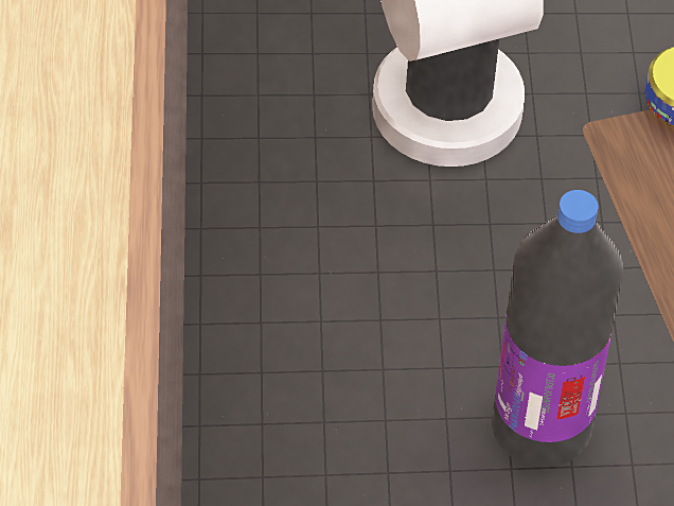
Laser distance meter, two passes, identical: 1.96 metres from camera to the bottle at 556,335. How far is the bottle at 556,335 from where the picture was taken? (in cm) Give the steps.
Distance from the camera ~ 196.0 cm (given)
No estimate is needed, so the answer is 196.0 cm.
